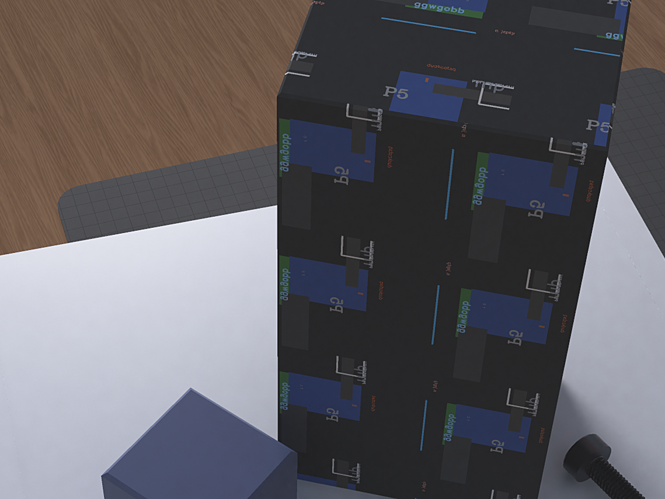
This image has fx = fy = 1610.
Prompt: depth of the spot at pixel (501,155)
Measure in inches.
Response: 15.6 in

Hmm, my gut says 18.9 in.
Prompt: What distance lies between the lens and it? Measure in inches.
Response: 15.6 in

